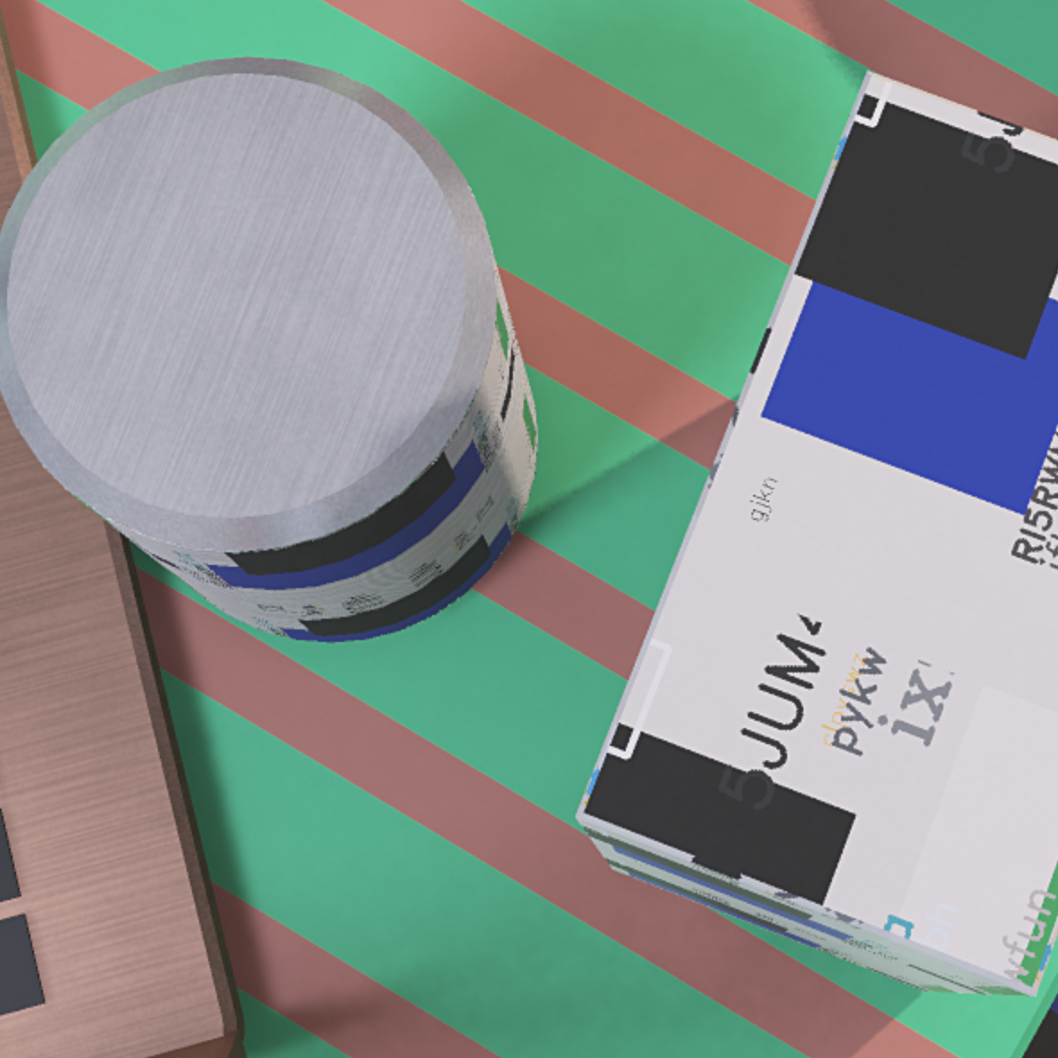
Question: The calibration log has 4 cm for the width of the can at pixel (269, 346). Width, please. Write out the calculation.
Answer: Physical size = 4.0 cm (your figure)
No estimate is needed, so the answer is 4.0 cm.
